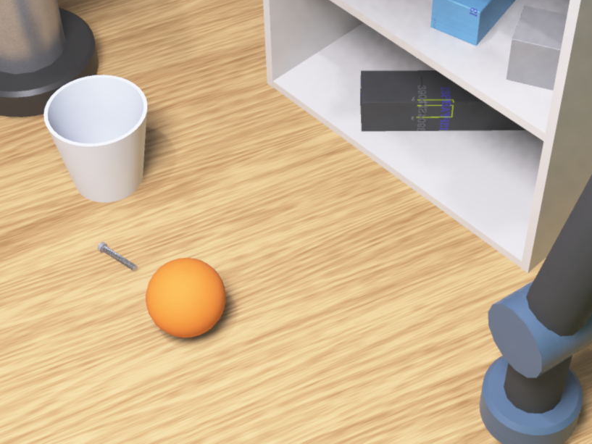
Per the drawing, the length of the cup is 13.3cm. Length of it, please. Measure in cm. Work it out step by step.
Real size = 13.3 cm (from the question)
There's nothing to calculate: the length is 13.3 cm.
